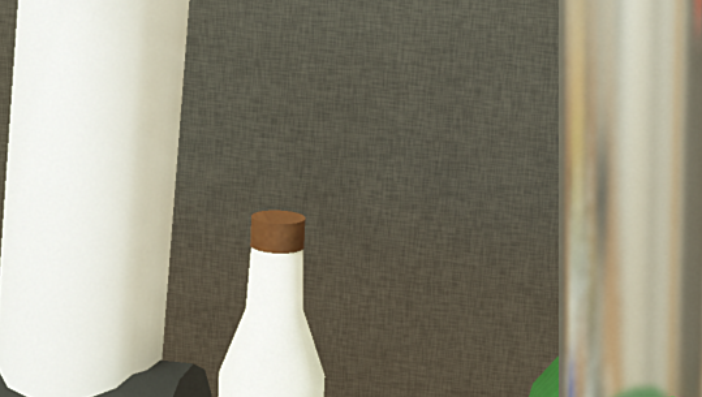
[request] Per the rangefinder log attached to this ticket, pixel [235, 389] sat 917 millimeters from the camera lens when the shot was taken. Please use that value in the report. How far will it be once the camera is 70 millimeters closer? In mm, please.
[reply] 847 millimeters
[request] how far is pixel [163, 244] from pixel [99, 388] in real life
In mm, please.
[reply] 63 millimeters
